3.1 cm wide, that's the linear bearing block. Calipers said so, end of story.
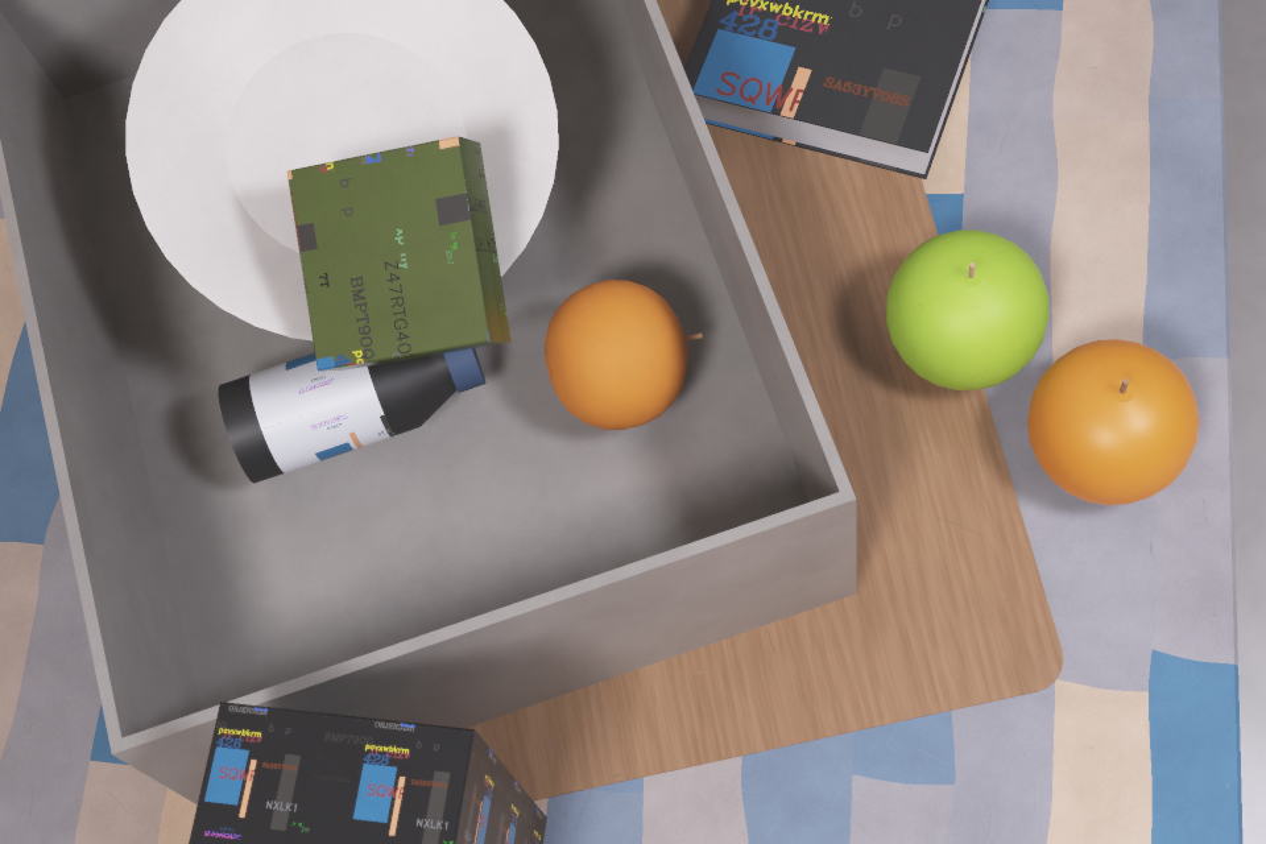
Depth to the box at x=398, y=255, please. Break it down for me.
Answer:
Physical size ≈ 8.1 cm
Opposite edges: (303, 268), (493, 238)
Size in pixels = √((493 − 303)² + (268 − 238)²) = 192 px
Focal length ≈ 1820 px
Depth = focal length × physical size ÷ size in pixels = 1820 × 8.1 ÷ 192 = 76.8 cm
